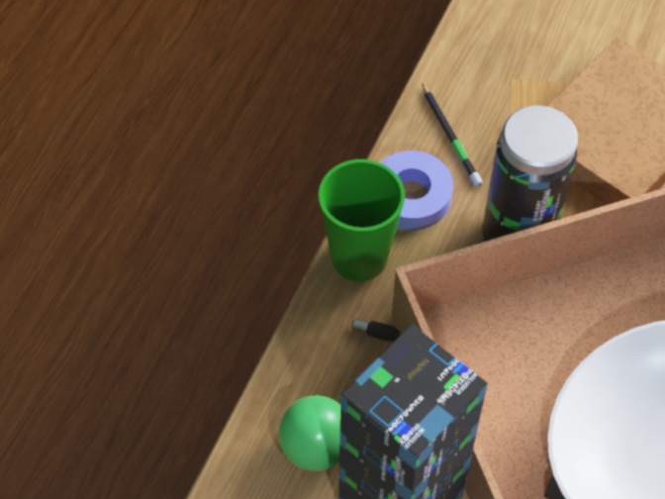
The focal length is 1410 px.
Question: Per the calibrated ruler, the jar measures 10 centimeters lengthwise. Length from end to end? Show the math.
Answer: True size = 10.0 cm (your figure)
So the length is 10.0 cm.
